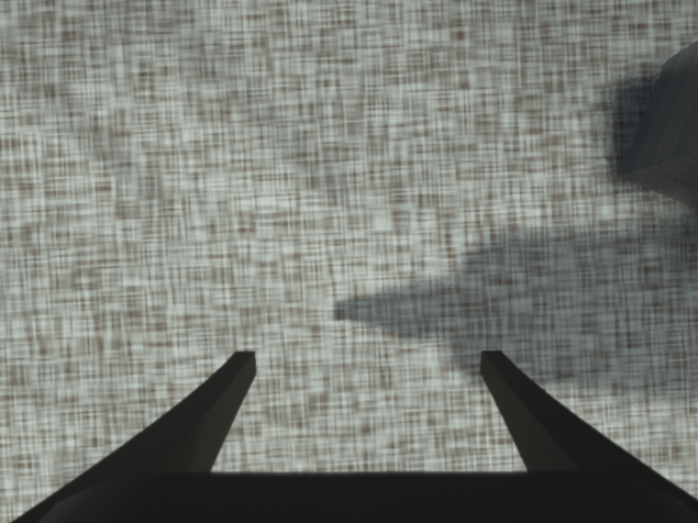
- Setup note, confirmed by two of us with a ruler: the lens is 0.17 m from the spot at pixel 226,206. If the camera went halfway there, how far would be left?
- 0.085 m
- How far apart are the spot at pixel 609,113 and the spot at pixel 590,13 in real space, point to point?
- 0.044 m
